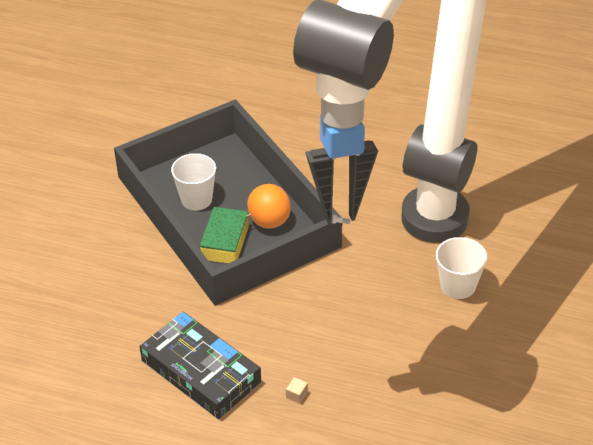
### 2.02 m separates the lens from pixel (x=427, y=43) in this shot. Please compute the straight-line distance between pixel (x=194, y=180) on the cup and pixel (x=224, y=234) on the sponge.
about 0.12 m

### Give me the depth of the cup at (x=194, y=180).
about 1.78 m

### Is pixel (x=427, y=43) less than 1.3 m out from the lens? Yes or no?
no

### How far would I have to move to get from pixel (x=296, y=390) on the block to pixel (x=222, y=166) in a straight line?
about 0.42 m

